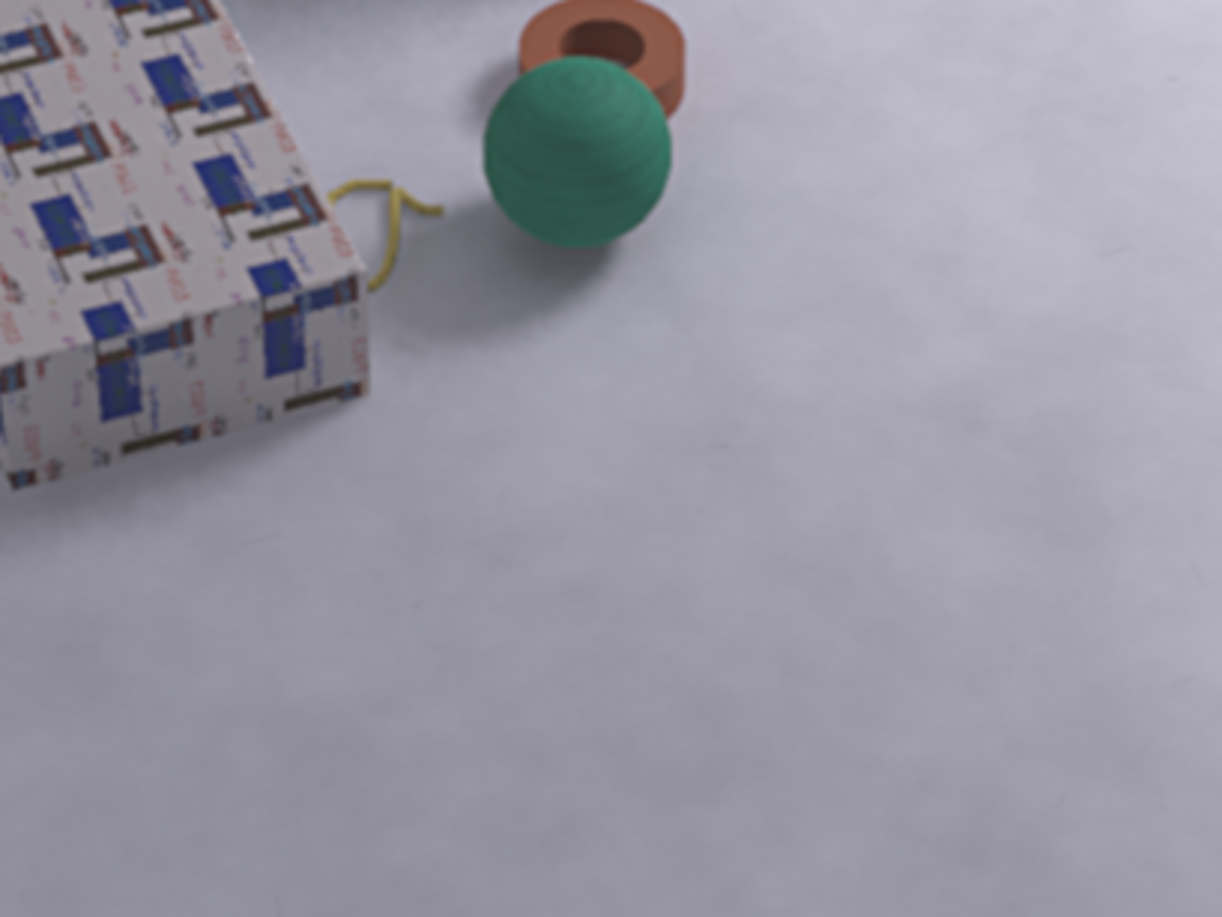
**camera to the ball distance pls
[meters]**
1.55 m

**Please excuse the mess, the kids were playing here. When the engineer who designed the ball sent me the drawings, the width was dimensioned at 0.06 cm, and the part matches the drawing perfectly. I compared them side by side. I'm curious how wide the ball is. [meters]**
About 0.06 m, going by the photo. Is 0.06 cm a typo?

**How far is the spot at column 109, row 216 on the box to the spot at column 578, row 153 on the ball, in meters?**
0.16 m

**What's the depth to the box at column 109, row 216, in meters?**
1.52 m

